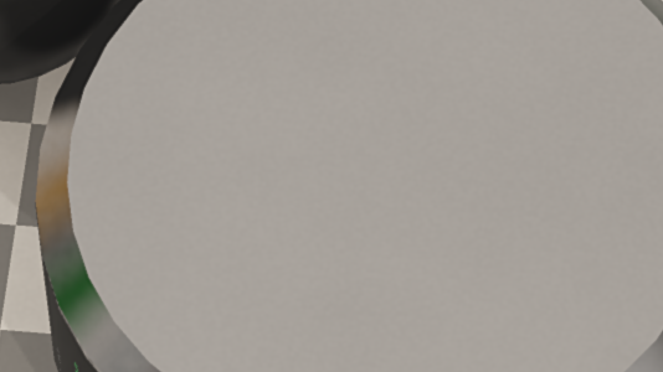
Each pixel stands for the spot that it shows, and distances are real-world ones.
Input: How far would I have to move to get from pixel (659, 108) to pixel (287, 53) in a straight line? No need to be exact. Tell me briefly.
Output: Somewhere around 5 cm.
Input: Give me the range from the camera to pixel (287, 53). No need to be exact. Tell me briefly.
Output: 56 cm, roughly.
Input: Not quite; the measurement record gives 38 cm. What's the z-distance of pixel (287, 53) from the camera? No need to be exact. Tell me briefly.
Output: Using the given value, 38 cm.
